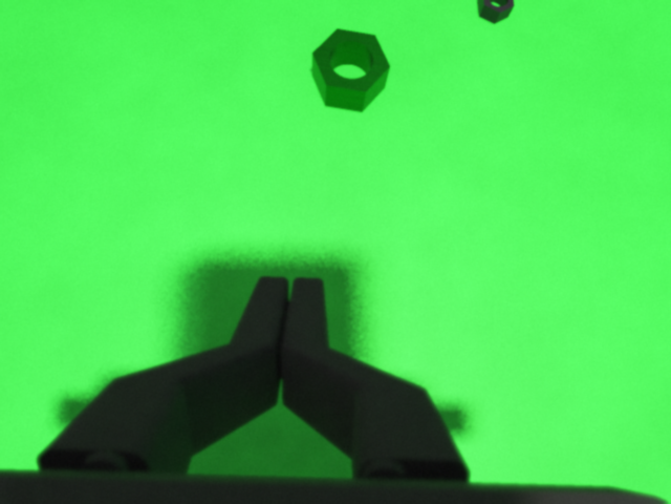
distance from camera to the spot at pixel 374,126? roughly 186 millimetres
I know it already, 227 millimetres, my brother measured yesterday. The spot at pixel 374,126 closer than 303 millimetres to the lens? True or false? true
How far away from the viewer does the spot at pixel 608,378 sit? roughly 199 millimetres
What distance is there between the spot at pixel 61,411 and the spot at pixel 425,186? roughly 176 millimetres
